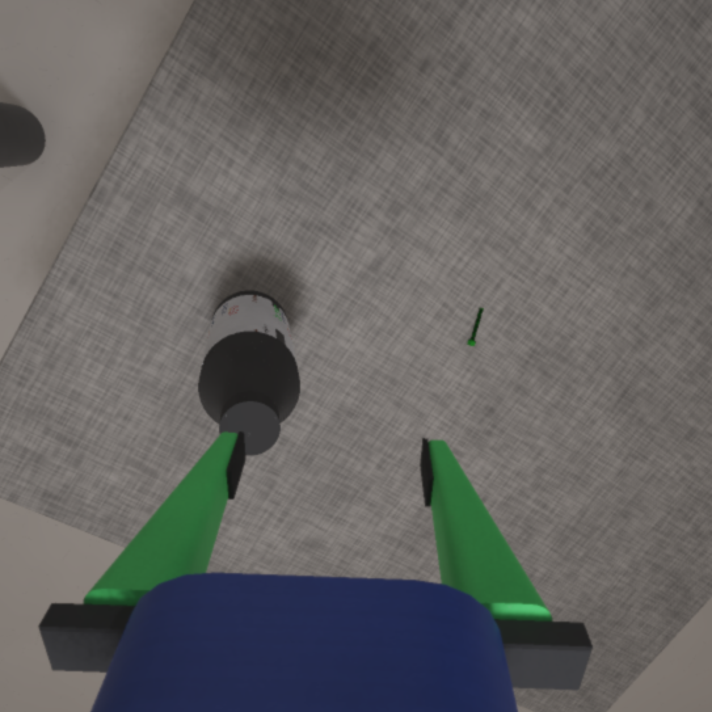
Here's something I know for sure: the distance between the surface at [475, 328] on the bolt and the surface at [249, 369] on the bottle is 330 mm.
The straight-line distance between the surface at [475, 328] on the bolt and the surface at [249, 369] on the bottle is 330 mm.
